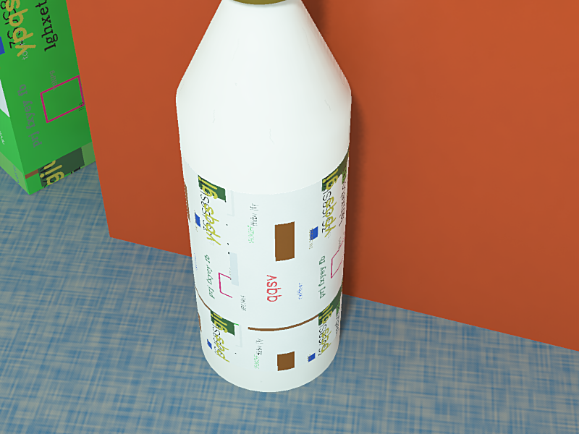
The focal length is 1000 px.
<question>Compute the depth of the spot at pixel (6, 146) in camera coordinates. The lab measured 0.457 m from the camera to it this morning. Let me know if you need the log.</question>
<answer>0.457 m</answer>
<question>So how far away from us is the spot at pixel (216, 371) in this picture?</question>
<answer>0.392 m</answer>
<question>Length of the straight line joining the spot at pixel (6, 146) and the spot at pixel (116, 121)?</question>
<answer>0.088 m</answer>
